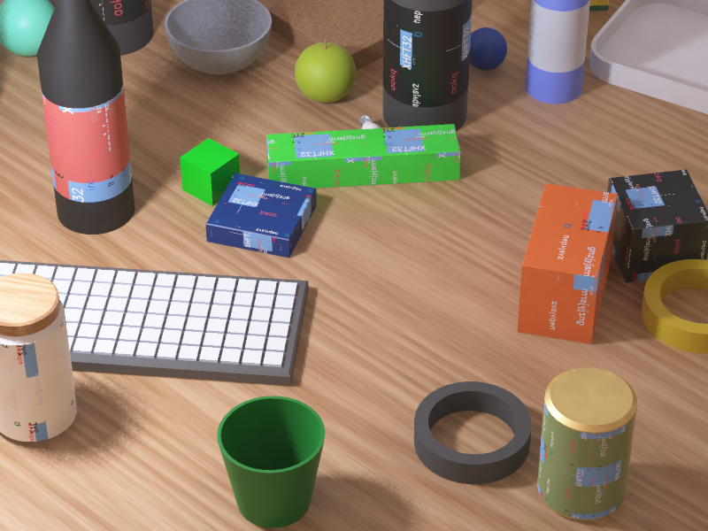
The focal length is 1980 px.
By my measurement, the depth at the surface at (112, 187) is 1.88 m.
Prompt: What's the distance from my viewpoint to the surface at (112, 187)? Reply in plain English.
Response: The camera depth at the surface at (112, 187) is 1.88 m.

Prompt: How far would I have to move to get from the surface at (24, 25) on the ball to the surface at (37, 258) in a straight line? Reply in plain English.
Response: Measured in 3D, the distance from the surface at (24, 25) on the ball to the surface at (37, 258) is 0.33 m.

